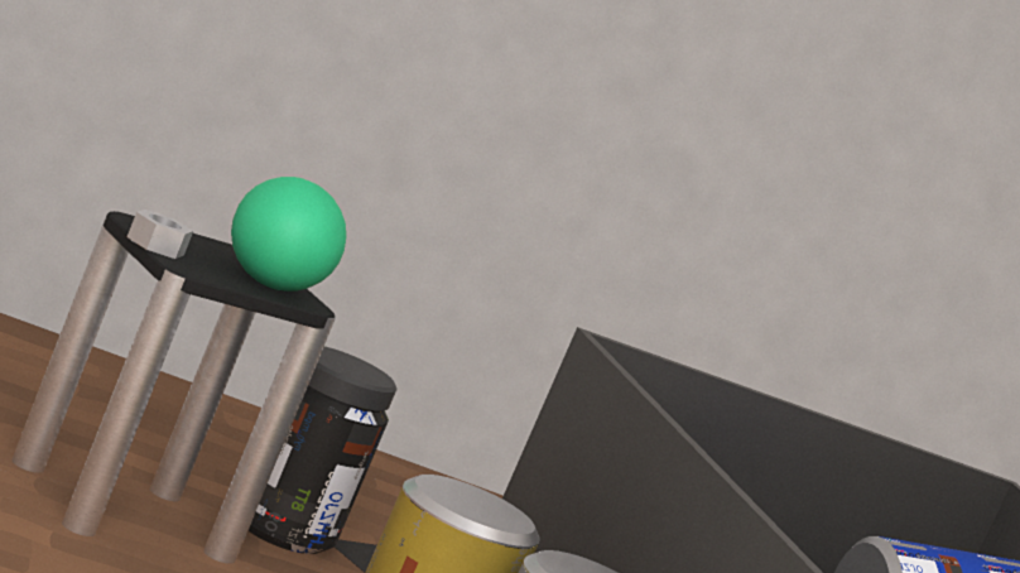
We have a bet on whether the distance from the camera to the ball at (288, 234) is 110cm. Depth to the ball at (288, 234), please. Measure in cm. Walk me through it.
True span: about 5.6 cm
Opposite edges: (231, 234), (346, 234)
Span in pixels = 346 - 231 = 115 px
Focal length: about 2530 px
Distance = focal length * true span / span in pixels = 2530 * 5.6 / 115 = 123.2 cm
